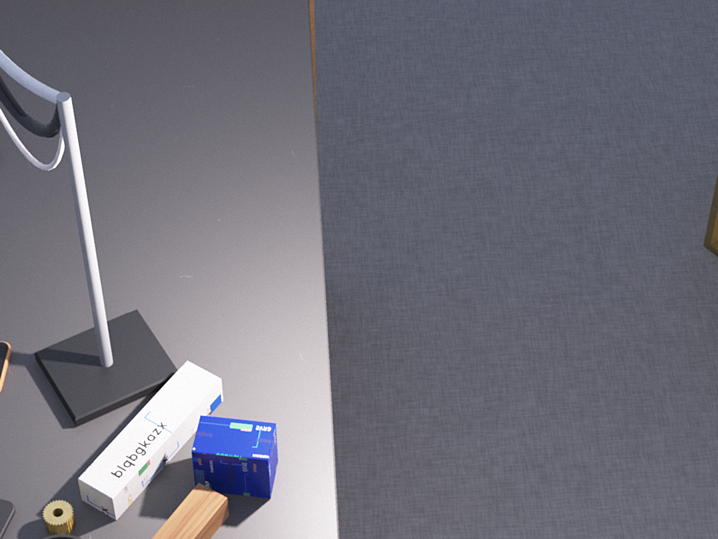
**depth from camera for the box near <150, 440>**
1.94 m

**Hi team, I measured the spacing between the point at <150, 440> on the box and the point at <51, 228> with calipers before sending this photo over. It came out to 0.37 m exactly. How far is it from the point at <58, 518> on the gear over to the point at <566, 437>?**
1.24 m

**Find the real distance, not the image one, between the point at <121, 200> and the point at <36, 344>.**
0.23 m

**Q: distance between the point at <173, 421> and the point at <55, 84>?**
0.6 m

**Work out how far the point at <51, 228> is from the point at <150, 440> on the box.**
0.37 m

